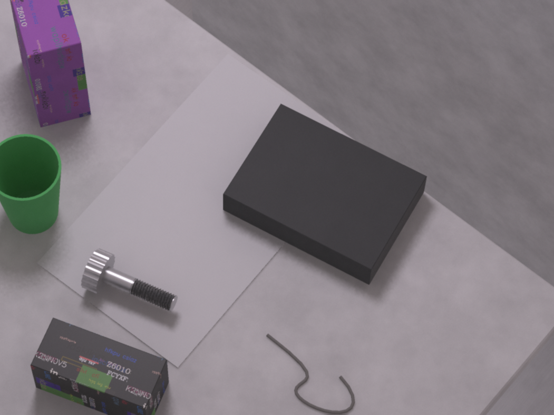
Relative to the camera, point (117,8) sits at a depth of 2.46m.
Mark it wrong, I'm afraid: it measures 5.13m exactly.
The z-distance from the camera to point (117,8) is 5.13m.
